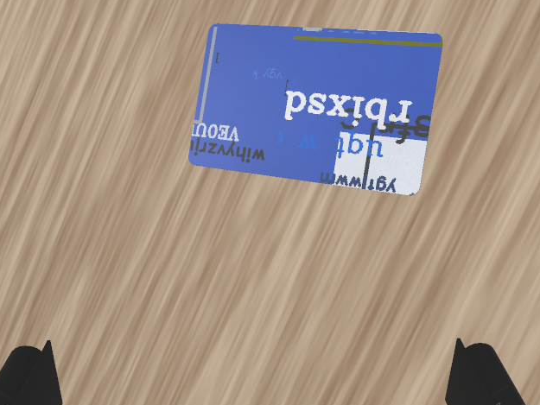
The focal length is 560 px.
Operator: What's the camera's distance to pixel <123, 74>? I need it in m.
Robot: about 0.225 m
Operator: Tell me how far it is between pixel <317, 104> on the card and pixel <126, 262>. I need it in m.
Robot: about 0.096 m
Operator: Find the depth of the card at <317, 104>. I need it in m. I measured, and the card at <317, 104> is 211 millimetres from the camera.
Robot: 0.211 m
